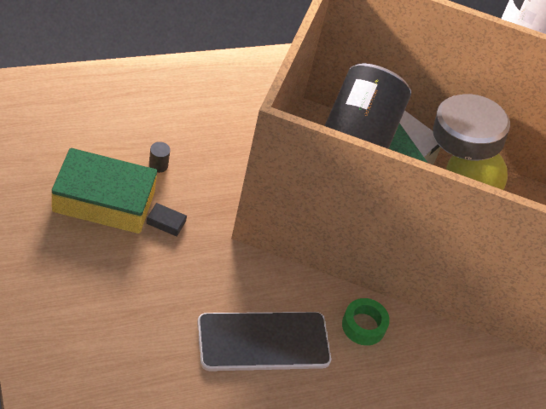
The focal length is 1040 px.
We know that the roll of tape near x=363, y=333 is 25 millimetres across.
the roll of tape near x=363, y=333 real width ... 25 millimetres
